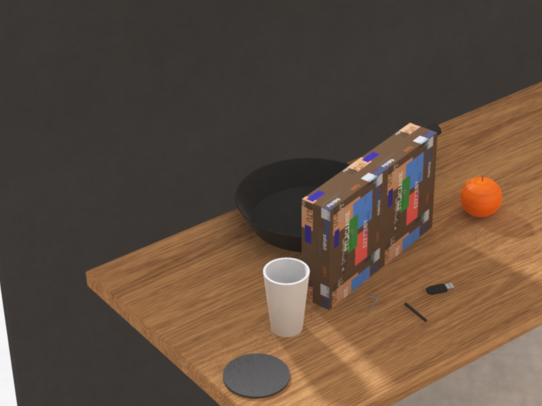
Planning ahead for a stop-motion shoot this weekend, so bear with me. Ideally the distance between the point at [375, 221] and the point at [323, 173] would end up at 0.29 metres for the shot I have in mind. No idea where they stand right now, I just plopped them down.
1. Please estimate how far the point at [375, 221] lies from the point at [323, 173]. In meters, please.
Around 0.28 m.
